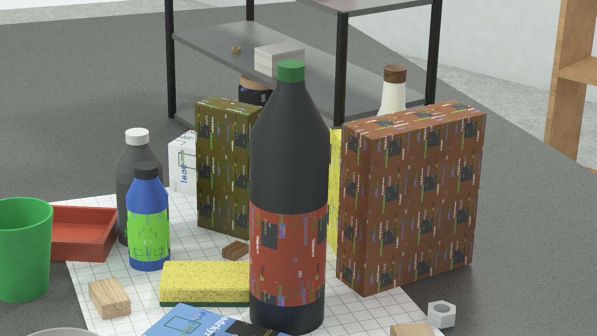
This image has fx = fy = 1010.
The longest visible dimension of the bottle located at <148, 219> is 0.142 metres.
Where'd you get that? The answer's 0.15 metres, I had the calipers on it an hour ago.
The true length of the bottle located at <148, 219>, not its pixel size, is 0.15 metres.
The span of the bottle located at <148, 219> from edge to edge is 0.055 metres.
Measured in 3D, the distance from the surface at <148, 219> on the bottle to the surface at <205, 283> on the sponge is 0.123 metres.
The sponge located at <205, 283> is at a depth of 1.276 metres.
